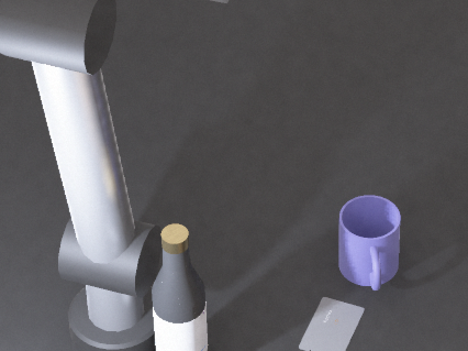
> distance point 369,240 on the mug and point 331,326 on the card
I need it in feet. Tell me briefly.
Around 0.4 ft, point to point.
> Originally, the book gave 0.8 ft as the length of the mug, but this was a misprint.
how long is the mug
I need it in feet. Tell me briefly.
Somewhere around 0.4 ft.
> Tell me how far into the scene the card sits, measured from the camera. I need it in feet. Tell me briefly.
About 8.6 ft.
